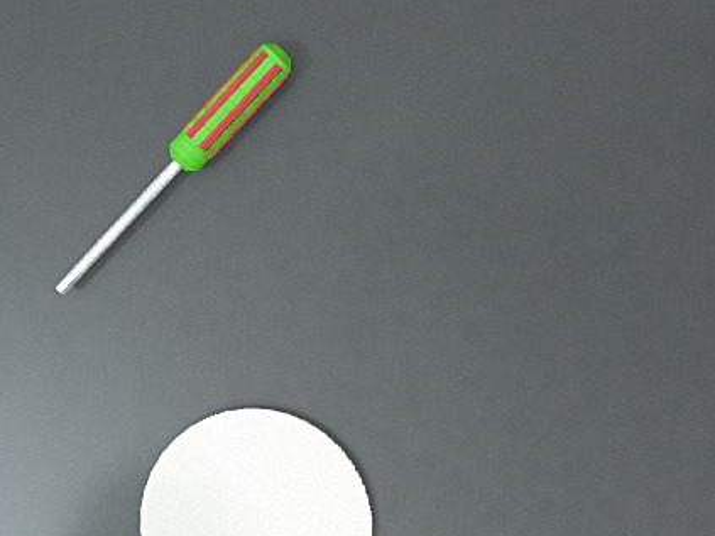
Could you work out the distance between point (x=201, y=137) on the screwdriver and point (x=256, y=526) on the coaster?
about 148 mm

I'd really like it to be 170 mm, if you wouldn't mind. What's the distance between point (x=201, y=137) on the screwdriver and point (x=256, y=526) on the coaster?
about 148 mm

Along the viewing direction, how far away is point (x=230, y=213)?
about 407 mm

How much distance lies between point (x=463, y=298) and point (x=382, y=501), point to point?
about 82 mm

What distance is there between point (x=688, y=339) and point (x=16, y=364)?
about 254 mm

